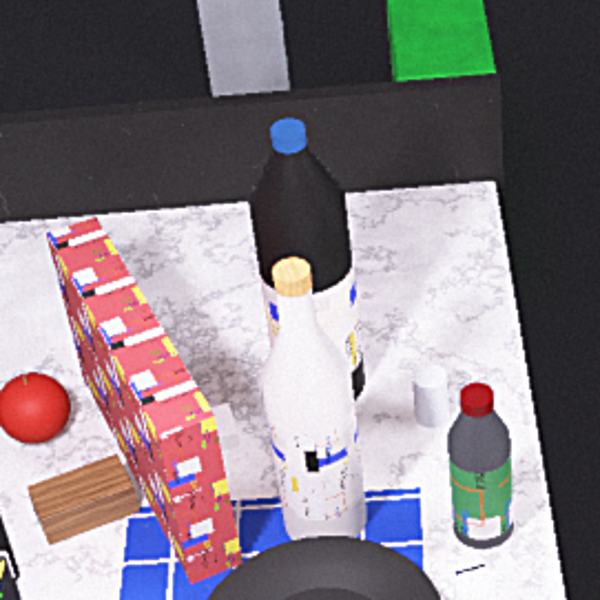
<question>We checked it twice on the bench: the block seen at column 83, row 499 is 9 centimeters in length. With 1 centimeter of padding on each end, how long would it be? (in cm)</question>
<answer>11 centimeters</answer>
